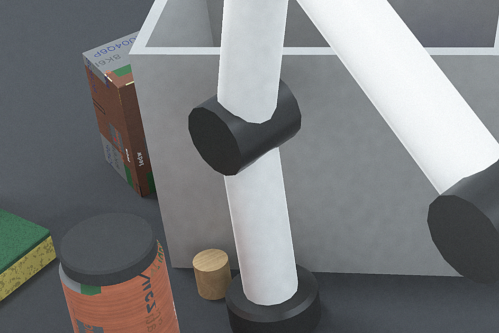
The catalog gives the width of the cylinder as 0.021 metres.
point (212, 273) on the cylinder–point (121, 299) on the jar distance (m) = 0.111
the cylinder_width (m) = 0.021
